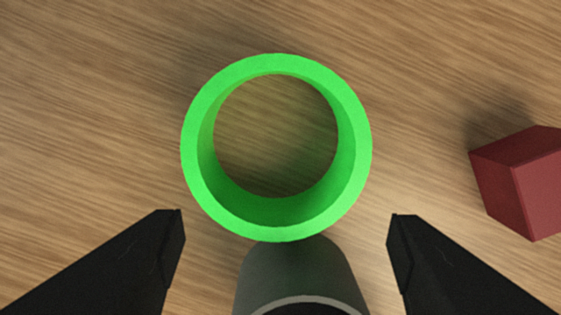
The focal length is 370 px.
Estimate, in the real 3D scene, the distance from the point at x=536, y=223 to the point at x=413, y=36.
12 cm
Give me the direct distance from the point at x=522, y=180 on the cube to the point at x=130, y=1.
22.9 cm
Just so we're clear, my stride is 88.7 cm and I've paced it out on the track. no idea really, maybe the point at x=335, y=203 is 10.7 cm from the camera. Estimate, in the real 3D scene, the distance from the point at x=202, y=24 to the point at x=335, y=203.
12.5 cm
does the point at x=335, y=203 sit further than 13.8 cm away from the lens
yes
